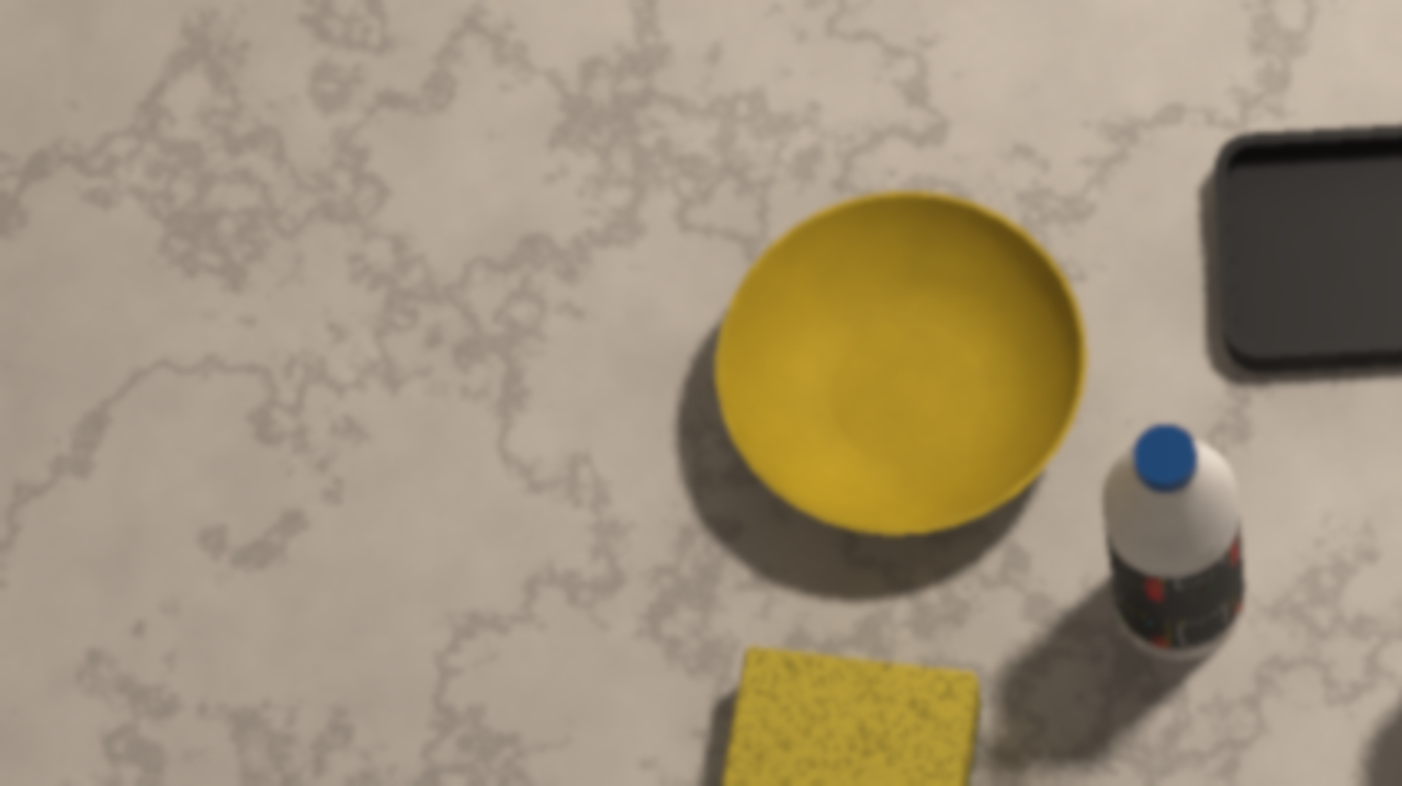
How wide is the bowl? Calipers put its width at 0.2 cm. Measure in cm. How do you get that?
0.2 cm can't be right, so I'll go by the picture.
Depth ≈ 306.5 cm
Opposite edges: (719, 363), (1084, 363)
Span in pixels = 1084 - 719 = 365 px
Focal length ≈ 6180 px
Actual span = depth × span in pixels / focal length = 306.5 × 365 / 6180 = 18.1 cm
